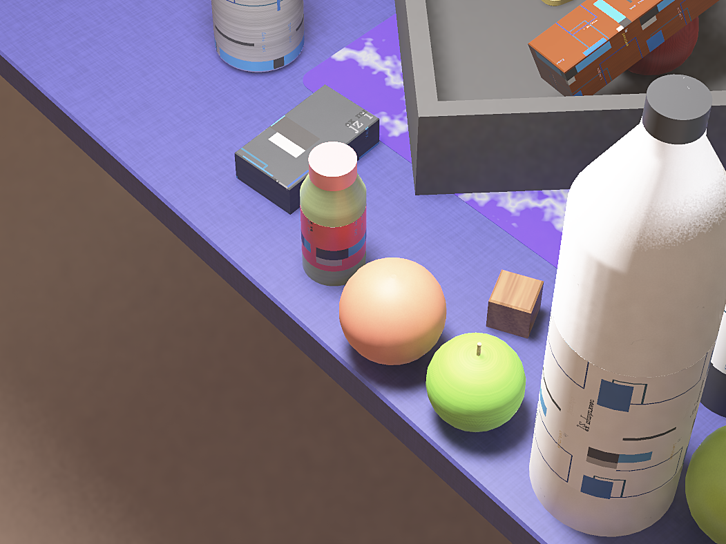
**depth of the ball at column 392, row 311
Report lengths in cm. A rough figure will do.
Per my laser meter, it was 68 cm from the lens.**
68

